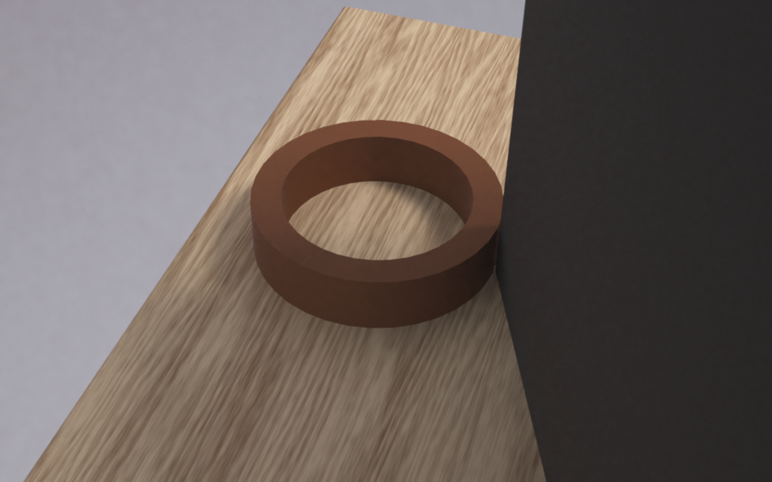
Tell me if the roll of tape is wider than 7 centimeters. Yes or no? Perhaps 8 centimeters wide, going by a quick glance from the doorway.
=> yes
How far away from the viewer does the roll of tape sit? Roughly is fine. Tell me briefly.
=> It's 42 centimeters away.
